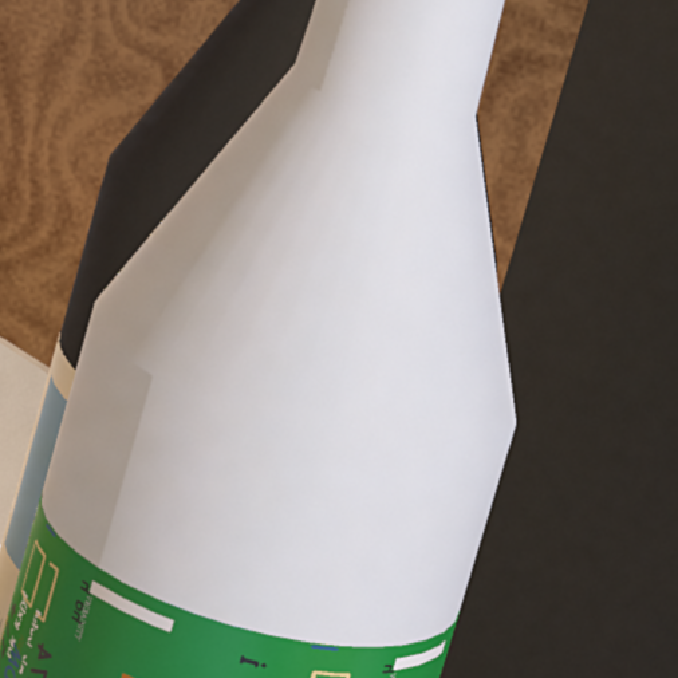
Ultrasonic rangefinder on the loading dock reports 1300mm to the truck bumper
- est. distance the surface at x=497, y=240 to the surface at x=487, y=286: 656mm
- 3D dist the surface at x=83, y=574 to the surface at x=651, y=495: 210mm
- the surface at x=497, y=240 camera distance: 1634mm
